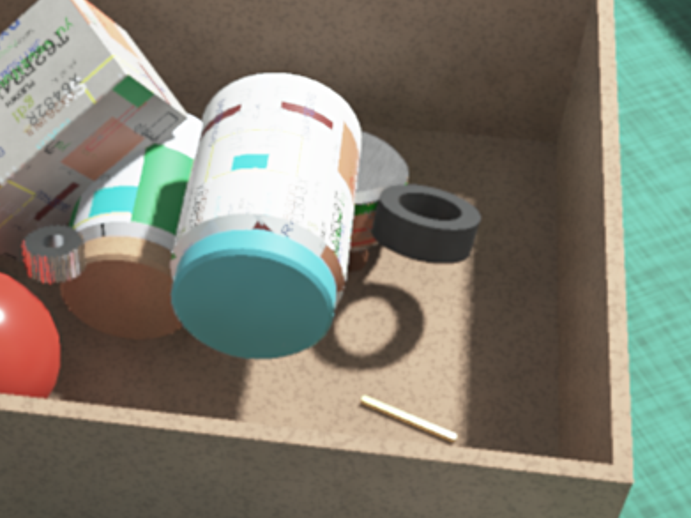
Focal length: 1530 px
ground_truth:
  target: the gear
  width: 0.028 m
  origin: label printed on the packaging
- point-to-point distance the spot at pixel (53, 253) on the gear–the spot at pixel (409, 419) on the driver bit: 0.191 m.
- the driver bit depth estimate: 0.744 m.
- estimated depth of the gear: 0.714 m.
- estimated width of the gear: 0.028 m.
